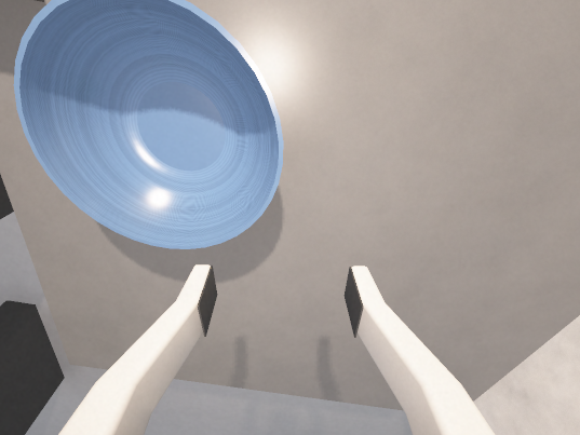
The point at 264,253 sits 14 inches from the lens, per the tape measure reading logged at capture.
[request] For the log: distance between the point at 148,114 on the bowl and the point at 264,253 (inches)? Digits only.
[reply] 8
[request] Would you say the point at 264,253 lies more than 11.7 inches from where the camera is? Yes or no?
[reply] yes
